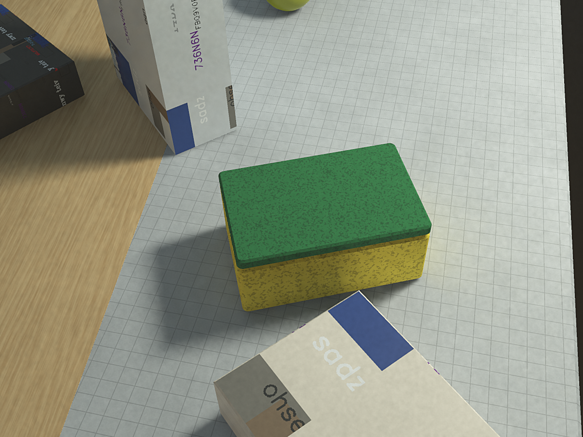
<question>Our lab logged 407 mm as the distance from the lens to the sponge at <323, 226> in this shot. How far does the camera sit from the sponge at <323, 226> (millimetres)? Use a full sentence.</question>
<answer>The distance between the lens and the sponge at <323, 226> is 407 mm.</answer>
